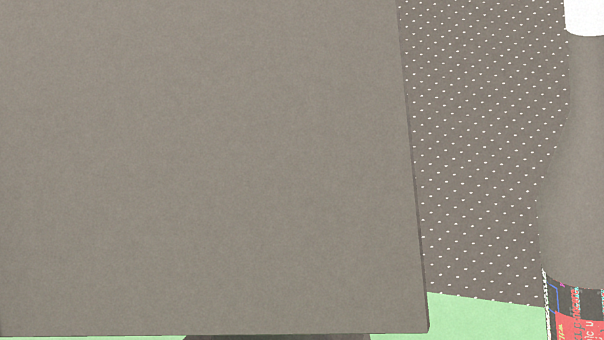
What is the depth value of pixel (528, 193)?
458 cm
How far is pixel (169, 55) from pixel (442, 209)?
282 cm
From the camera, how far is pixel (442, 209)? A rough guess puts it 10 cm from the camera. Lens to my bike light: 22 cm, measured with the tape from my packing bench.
456 cm
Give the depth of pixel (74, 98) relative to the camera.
178 cm
